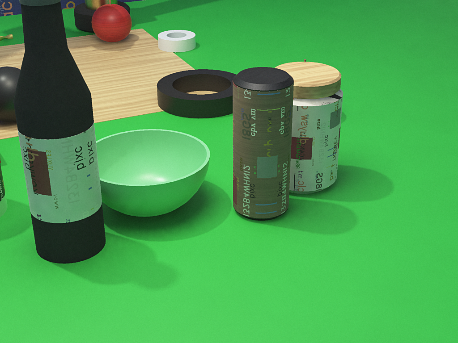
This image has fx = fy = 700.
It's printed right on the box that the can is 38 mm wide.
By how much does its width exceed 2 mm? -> 36 mm
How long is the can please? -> 103 mm
